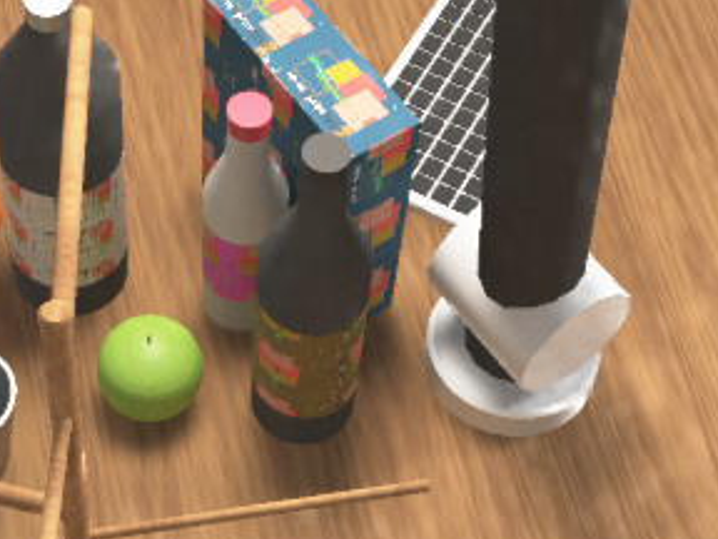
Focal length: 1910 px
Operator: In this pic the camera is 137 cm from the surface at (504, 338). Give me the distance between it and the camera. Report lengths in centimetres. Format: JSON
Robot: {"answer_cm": 137}
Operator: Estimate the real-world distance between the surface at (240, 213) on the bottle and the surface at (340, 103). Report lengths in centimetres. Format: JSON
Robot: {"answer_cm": 11.4}
